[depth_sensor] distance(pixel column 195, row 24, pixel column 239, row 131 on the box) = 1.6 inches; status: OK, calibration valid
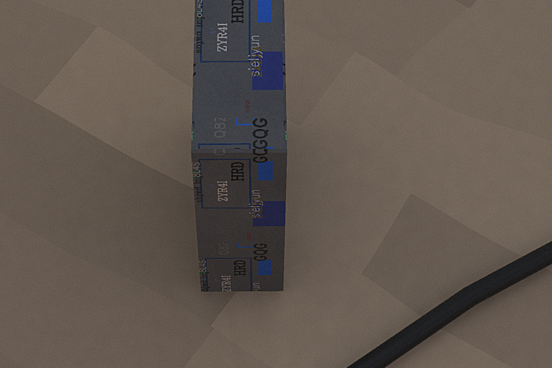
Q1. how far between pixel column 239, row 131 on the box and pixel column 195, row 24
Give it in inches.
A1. 1.6

